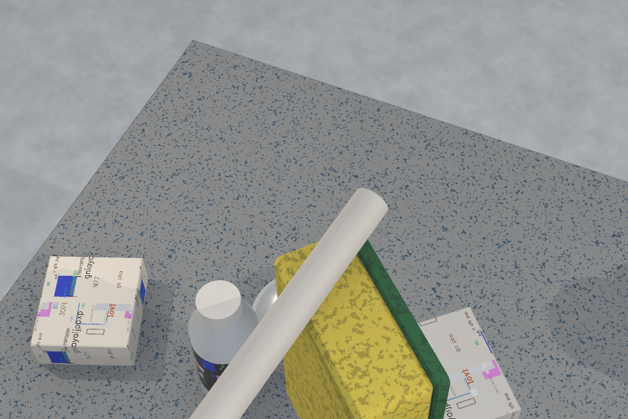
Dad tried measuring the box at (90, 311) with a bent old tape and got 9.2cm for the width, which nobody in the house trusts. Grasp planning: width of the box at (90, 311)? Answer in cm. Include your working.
Depth ≈ 78.2 cm
Edge pixels: (38, 309), (142, 312)
Span in the image = √((142 − 38)² + (312 − 309)²) = 104 px
Focal length ≈ 1040 px
True span = depth × span in the image ÷ focal length = 78.2 × 104 ÷ 1040 = 7.8 cm
